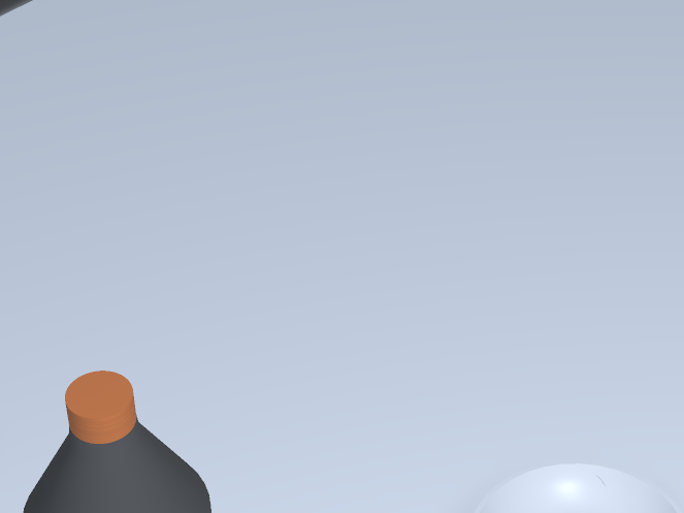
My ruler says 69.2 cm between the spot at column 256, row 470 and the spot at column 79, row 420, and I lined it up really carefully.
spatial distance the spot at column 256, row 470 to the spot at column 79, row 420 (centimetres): 69.2
